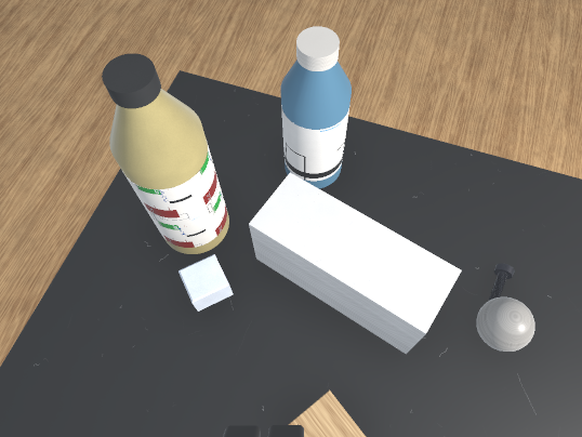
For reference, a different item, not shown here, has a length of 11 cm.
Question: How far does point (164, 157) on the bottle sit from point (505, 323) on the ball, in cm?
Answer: 27.4 cm

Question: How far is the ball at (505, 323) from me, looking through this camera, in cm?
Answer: 35.4 cm

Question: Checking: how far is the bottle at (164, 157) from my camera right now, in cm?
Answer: 30.7 cm

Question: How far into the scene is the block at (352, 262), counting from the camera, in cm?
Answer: 34.9 cm

